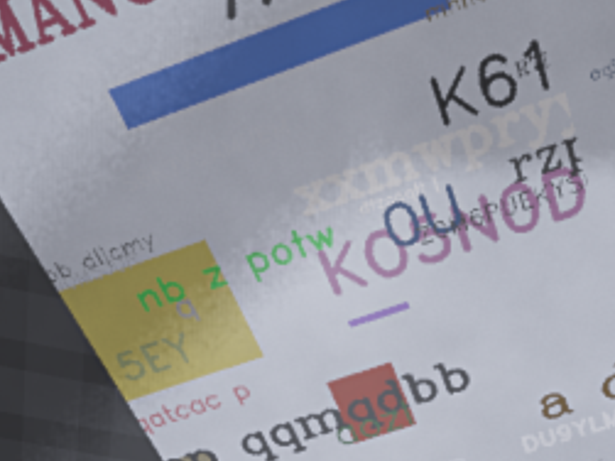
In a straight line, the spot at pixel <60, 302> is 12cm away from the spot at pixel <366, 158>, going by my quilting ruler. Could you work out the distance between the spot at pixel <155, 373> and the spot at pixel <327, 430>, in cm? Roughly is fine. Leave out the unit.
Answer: 7
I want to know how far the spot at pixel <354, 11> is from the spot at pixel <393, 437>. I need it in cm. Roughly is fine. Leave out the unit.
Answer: 16
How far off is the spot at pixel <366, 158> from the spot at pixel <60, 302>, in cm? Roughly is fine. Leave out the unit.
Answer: 12
